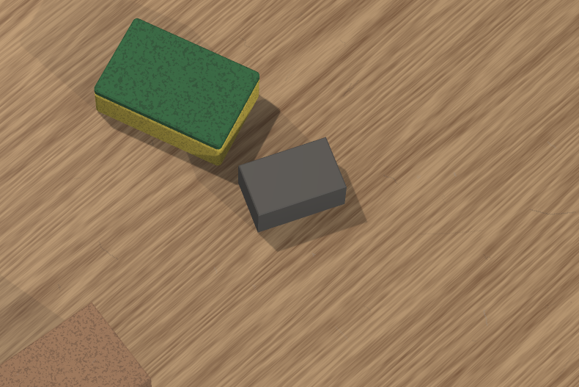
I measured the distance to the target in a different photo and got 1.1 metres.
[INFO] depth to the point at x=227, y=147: 1.5 metres
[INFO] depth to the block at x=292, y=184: 1.5 metres
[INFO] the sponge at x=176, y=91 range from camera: 1.5 metres
